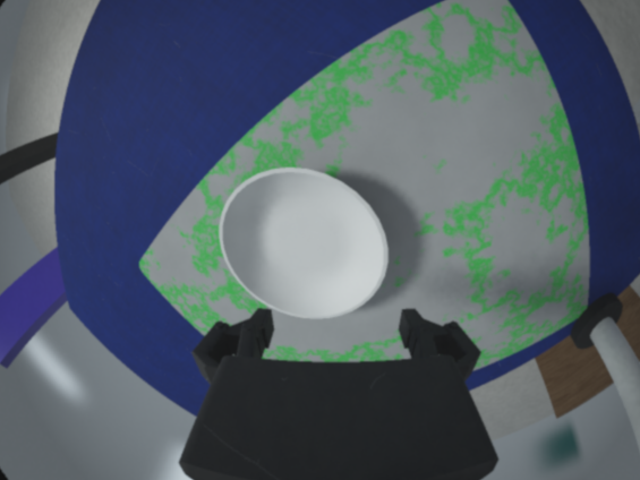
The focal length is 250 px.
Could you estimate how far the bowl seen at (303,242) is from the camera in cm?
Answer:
20.5 cm from the camera.
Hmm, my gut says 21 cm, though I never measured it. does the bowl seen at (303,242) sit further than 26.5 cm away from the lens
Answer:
Nope.
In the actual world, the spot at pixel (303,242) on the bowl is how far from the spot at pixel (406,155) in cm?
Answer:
It comes to 10.5 cm.
